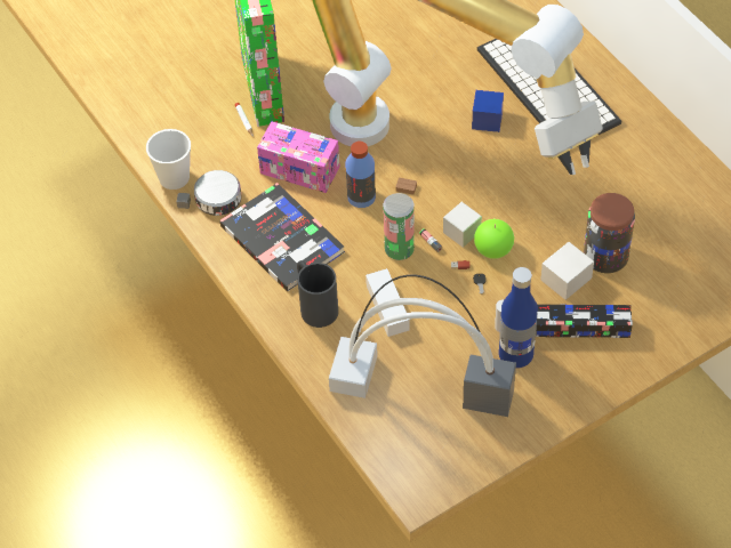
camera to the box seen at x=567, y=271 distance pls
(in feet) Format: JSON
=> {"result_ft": 10}
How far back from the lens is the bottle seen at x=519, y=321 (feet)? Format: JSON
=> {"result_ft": 9.4}
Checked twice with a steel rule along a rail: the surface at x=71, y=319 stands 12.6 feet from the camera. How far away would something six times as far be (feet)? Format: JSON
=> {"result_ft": 75.6}
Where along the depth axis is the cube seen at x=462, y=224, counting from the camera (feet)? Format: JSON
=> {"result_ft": 10.2}
